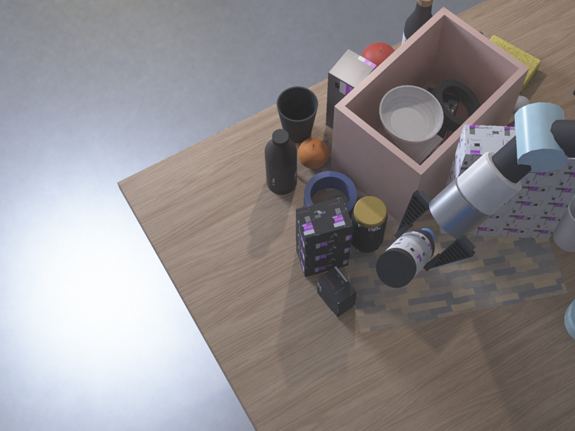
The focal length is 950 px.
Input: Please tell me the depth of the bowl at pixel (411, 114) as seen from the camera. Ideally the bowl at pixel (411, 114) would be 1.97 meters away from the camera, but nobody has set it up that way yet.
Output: approximately 1.74 meters
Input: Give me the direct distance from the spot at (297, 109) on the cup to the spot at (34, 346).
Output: approximately 1.25 meters
